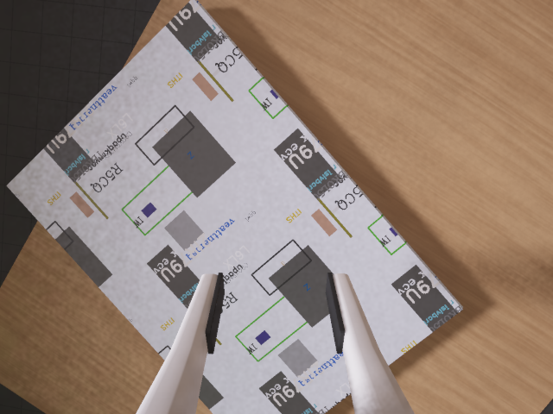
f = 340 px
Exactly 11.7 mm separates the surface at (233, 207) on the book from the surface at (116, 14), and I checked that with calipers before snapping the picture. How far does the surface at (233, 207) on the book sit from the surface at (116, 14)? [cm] About 11.7 cm, going by the photo. Is 11.7 mm a typo?
